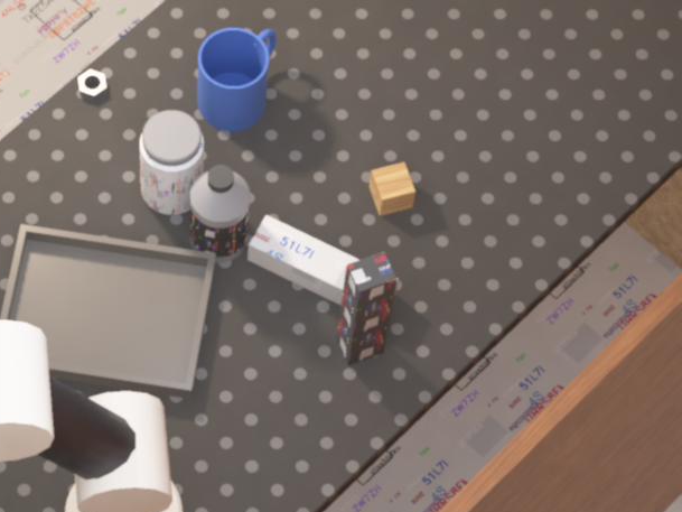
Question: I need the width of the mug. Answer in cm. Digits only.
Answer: 8

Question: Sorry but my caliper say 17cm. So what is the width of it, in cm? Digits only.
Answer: 17

